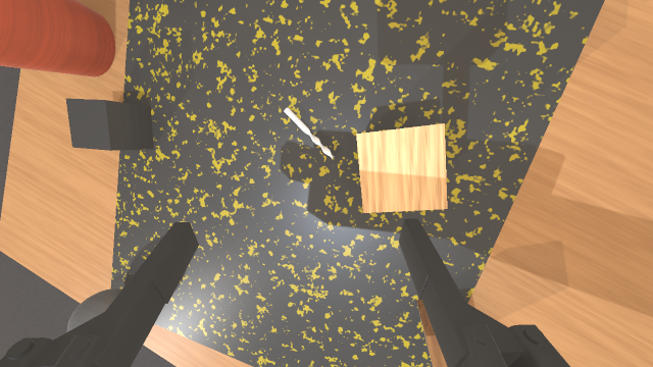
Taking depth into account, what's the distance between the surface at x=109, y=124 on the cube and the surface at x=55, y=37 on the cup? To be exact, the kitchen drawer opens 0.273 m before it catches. 0.071 m
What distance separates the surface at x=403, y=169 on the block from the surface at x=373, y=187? 0.018 m
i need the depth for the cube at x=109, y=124 0.197 m
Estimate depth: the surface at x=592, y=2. 0.155 m
